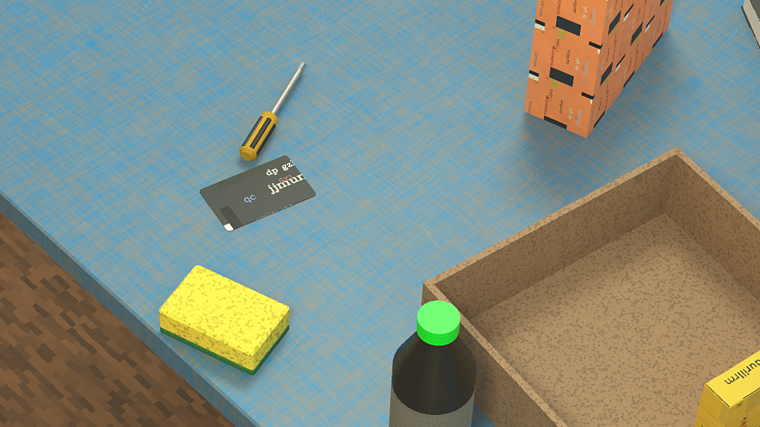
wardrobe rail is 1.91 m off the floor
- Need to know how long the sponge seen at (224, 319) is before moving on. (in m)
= 0.09
